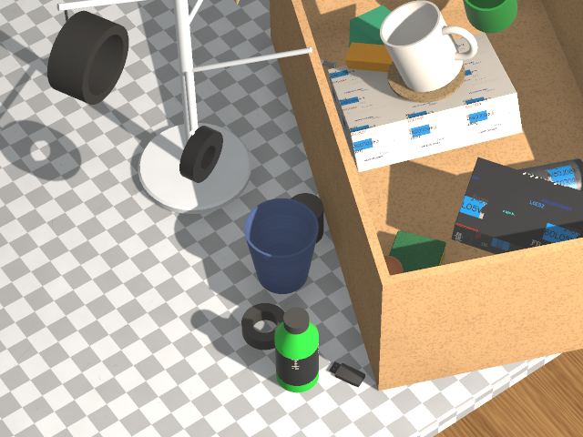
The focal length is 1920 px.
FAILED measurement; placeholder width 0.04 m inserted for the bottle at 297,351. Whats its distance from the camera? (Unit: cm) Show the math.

Real span ~ 5.0 cm
Opposite edges: (275, 349), (318, 349)
Apparent span = 318 - 275 = 43 px
Distance = focal length * real span / apparent span = 1920 * 5.0 / 43 = 223.3 cm
